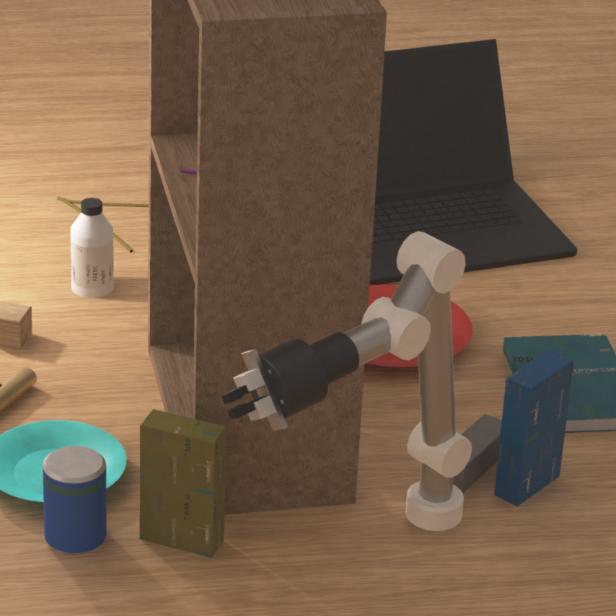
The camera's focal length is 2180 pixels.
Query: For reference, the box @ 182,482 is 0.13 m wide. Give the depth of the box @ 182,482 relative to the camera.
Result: Around 3.28 m
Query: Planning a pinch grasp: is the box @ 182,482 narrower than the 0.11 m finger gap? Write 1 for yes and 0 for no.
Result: 0
